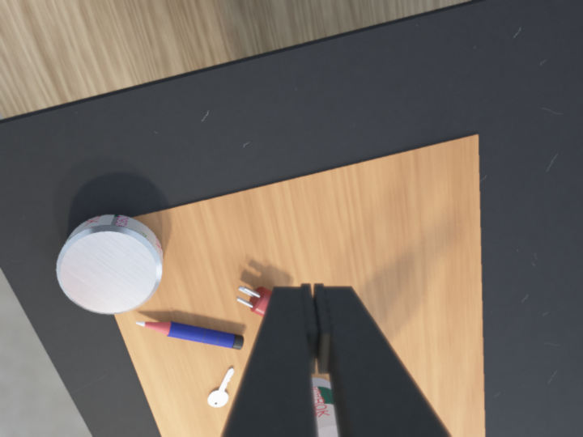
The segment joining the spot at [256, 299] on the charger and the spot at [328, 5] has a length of 1055 mm.
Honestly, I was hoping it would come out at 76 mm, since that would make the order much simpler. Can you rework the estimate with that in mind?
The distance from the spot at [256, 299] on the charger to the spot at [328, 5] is 1055 mm.
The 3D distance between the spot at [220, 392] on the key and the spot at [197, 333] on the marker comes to 88 mm.
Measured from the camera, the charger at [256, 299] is 451 mm away.
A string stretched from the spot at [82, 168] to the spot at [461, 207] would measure 372 mm.
